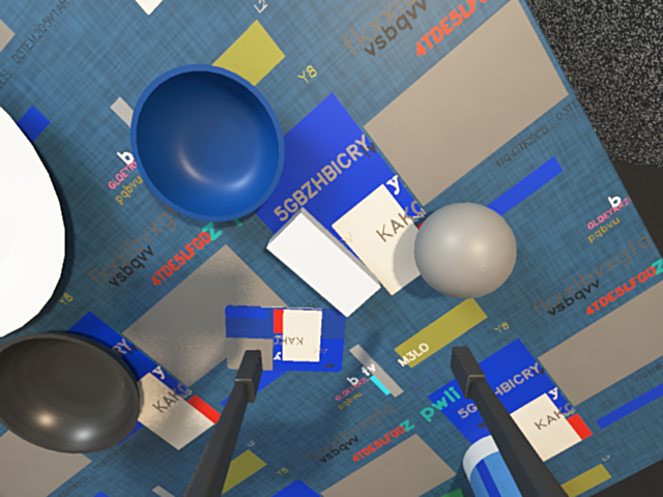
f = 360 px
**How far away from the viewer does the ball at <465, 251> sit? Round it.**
about 18 centimetres

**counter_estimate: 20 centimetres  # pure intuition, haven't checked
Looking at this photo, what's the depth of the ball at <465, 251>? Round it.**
about 18 centimetres

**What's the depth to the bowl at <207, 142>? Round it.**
about 21 centimetres

